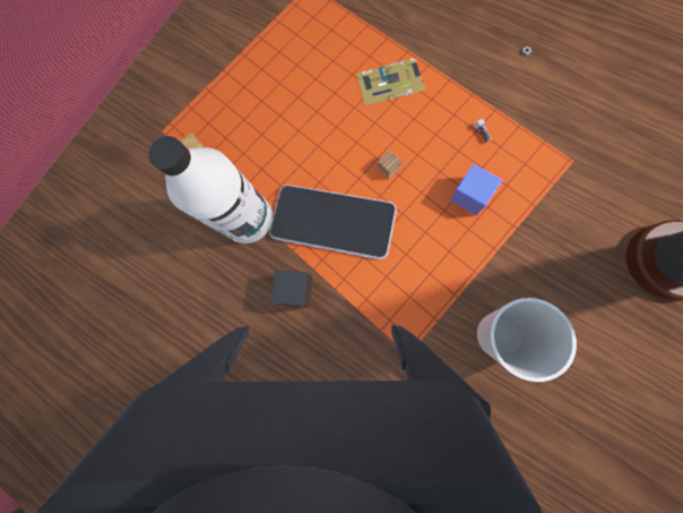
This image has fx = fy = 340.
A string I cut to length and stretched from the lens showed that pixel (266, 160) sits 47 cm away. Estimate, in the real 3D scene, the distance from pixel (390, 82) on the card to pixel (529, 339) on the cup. 37.5 cm
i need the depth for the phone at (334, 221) It's 43.4 cm away.
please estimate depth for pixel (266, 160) The depth is 47 cm.
